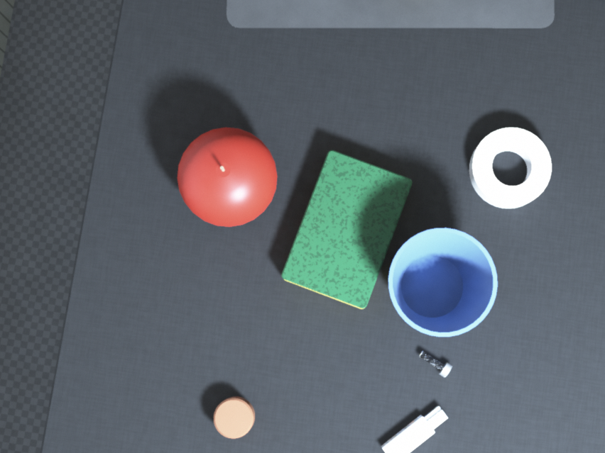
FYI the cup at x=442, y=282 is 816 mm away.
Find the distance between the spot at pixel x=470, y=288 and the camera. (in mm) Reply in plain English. The distance between the lens and the spot at pixel x=470, y=288 is 796 mm.
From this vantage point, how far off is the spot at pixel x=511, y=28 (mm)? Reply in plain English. Seen from the camera, the spot at pixel x=511, y=28 lies at a depth of 840 mm.
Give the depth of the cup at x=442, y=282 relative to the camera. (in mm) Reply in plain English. The distance between the lens and the cup at x=442, y=282 is 816 mm.
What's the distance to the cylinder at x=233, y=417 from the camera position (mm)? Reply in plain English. The distance from the camera to the cylinder at x=233, y=417 is 790 mm.
